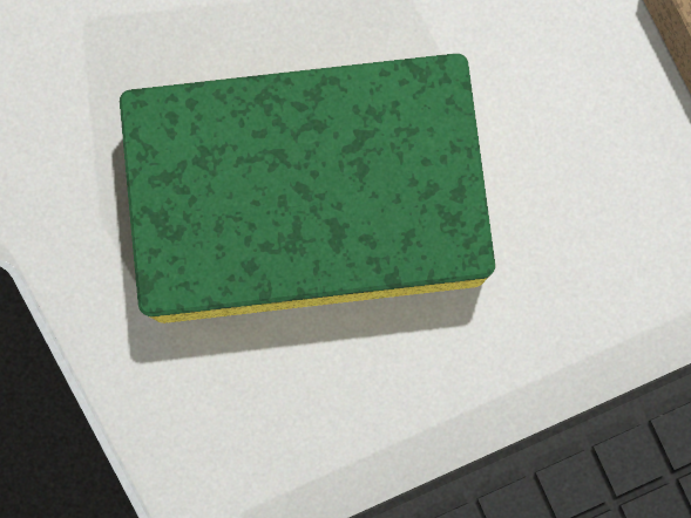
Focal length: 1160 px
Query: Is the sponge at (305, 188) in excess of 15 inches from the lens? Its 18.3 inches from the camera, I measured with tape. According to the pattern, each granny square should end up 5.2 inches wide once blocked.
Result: Yes
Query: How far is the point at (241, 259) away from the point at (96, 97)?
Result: About 4.3 inches
